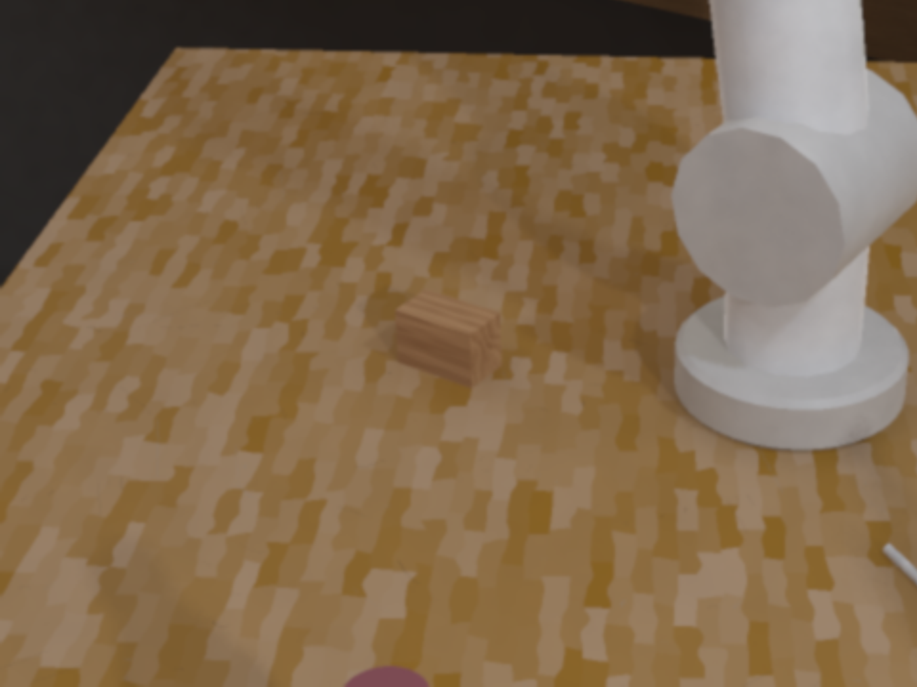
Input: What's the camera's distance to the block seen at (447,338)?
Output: 103.2 cm
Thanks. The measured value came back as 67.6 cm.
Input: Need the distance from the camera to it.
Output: 67.6 cm
